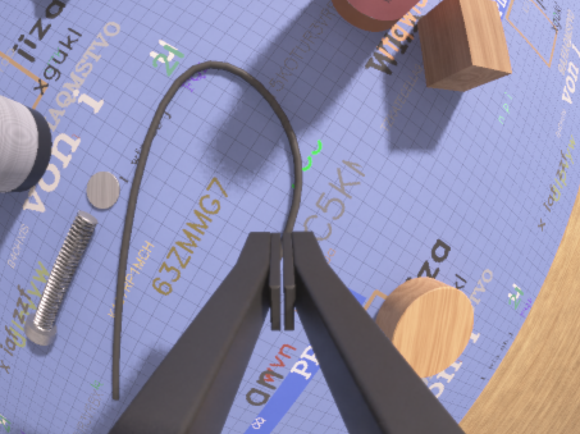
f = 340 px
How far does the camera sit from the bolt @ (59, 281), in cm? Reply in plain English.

Estimated at 13.5 cm.

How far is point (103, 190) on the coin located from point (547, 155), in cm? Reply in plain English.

About 28.9 cm, straight-line.

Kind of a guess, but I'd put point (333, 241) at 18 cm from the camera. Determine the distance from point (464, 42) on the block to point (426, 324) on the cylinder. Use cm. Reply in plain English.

About 14.3 cm apart.

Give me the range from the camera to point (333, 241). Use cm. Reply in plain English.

I'd estimate 17.1 cm.

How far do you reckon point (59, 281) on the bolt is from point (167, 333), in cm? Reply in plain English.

The distance is about 6.2 cm.

